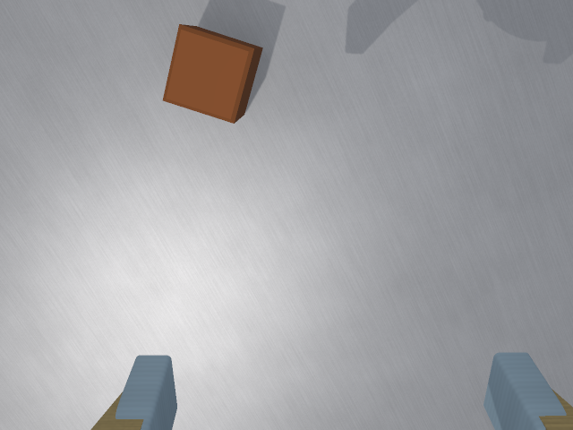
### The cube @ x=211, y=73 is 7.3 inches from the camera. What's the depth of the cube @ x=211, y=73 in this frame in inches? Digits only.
7.3

